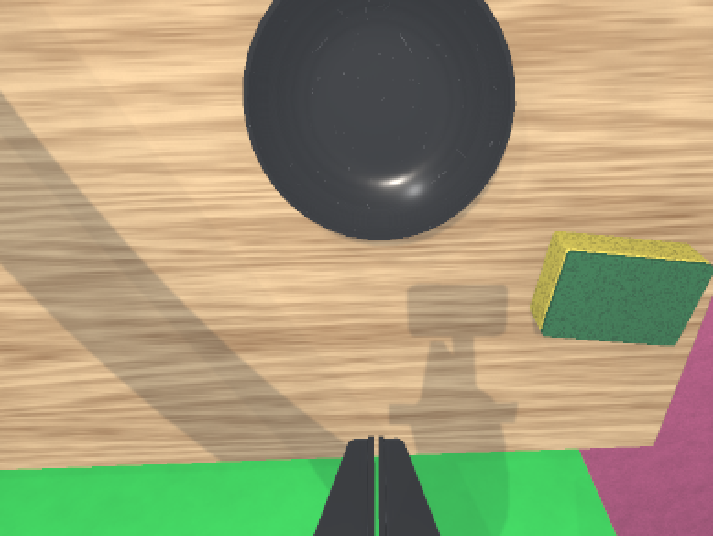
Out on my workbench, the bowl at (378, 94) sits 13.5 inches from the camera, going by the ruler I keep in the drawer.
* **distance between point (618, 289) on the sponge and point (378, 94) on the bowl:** 8.4 inches
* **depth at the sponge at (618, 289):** 14.2 inches
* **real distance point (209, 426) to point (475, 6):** 15.8 inches
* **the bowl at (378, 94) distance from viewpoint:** 13.5 inches
